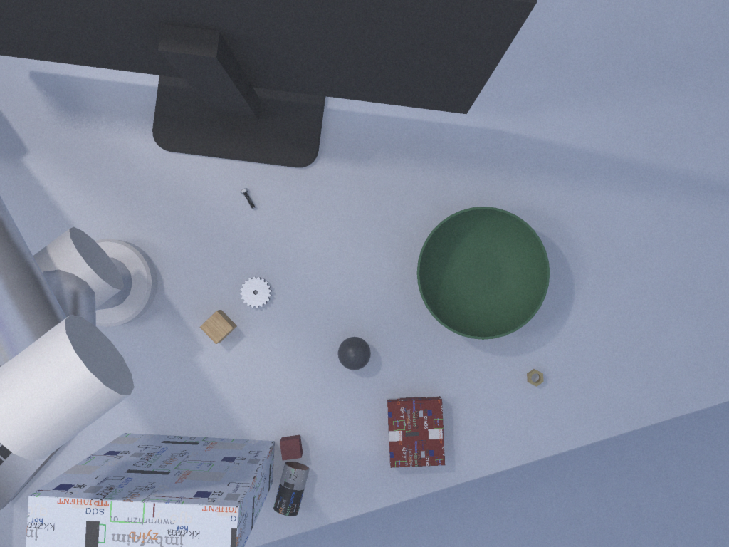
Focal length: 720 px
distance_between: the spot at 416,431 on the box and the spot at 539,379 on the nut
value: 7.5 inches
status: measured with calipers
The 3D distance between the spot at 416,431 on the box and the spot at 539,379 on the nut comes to 7.5 inches.
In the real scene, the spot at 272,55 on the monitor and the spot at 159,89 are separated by 11.5 inches, point to point.
